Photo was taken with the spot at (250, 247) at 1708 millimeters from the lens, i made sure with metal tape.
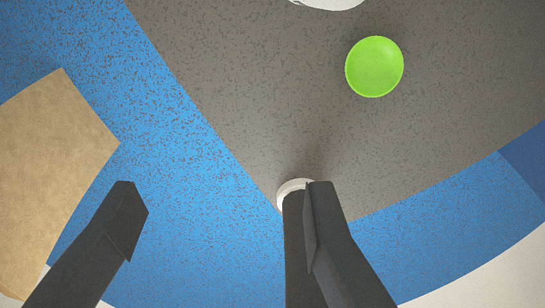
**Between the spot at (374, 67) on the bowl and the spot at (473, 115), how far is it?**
245 millimeters

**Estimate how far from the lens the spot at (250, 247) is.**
1708 millimeters

